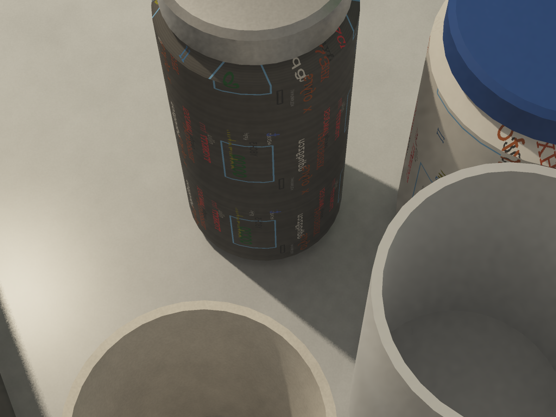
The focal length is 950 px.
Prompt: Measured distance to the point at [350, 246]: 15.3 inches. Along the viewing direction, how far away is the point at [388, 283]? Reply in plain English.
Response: That's 12 inches.

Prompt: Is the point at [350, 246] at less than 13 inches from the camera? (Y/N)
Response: N

